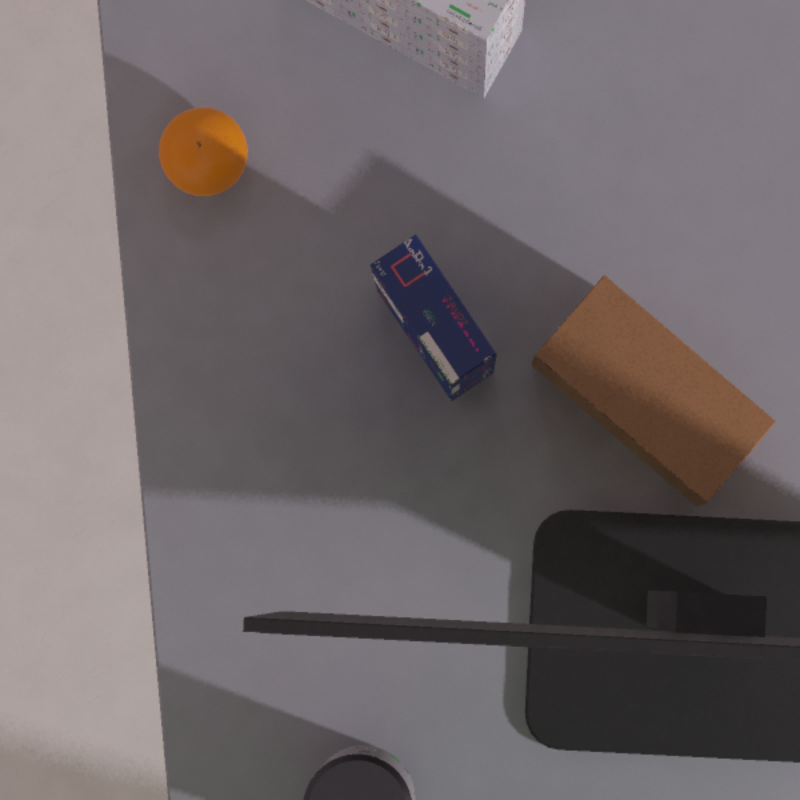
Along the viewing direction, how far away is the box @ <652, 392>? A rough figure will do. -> 1.9 m
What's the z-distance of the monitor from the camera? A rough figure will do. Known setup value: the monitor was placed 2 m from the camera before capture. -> 2 m
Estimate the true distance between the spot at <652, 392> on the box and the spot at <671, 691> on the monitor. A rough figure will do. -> 0.2 m
